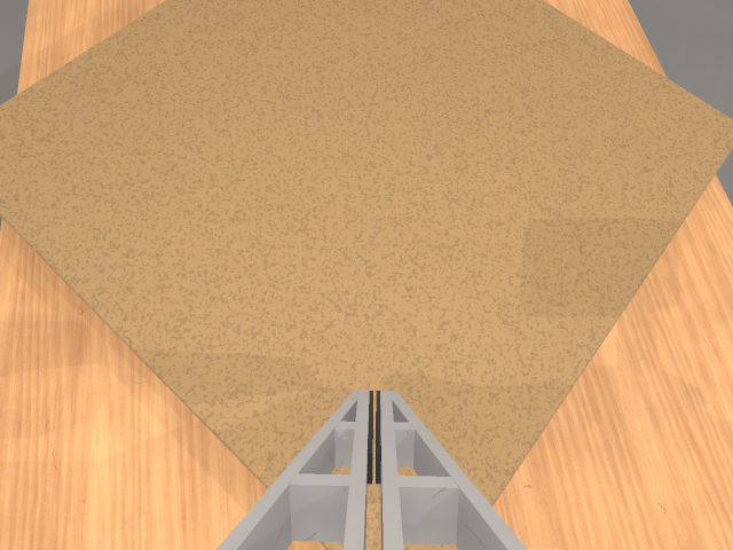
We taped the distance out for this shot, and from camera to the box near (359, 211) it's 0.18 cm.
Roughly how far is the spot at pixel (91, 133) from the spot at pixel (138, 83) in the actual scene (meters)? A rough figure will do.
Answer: I get 0.03 m.
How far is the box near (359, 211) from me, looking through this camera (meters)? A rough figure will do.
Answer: About 0.18 m, going by the photo. Is 0.18 cm a typo?
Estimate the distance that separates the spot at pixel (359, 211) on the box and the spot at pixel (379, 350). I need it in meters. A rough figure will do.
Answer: About 0.06 m, straight-line.
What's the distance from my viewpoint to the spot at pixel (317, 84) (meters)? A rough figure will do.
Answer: I'd say 0.2 m.
